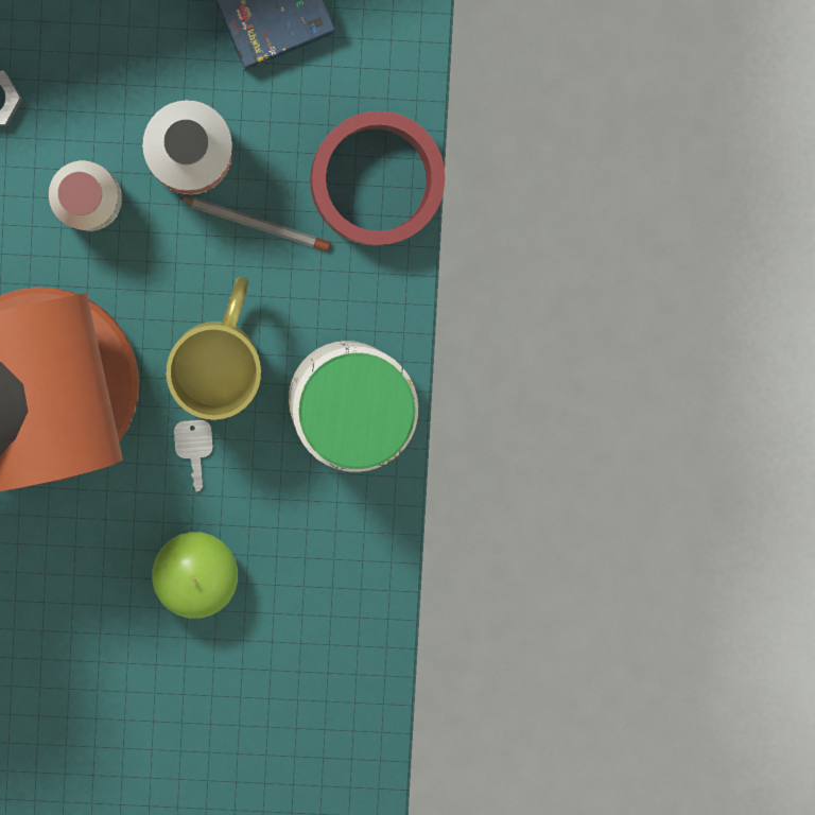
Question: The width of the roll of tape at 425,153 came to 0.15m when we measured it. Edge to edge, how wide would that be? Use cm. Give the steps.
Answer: Physical size = 15.0 cm (given)
No estimate is needed, so the answer is 15.0 cm.
